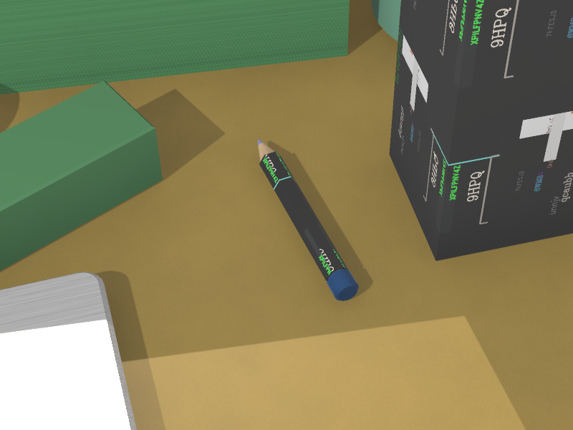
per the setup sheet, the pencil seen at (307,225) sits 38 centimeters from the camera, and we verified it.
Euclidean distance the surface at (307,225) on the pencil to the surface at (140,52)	10 centimeters.
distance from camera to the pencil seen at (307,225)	38 centimeters.
